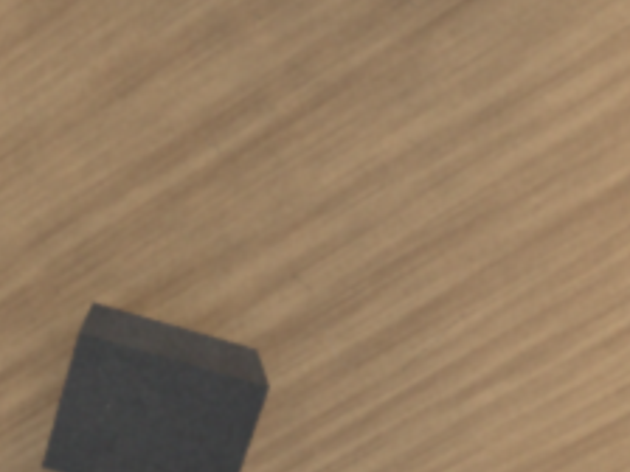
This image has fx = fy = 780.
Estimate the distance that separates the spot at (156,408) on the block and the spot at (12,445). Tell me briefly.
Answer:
Roughly 52mm.
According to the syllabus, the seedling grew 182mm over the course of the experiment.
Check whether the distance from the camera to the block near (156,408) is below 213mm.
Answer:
Yes.
